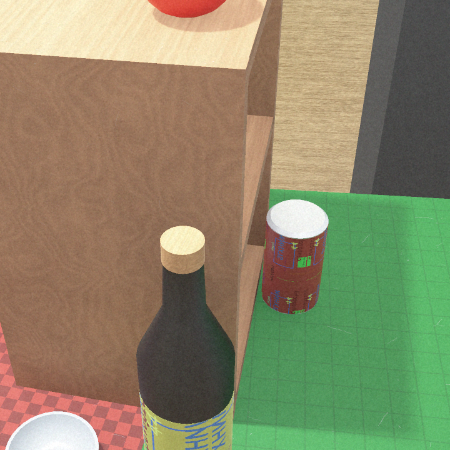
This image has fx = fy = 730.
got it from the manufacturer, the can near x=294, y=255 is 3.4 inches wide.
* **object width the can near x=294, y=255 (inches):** 3.4
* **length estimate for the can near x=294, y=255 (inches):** 7
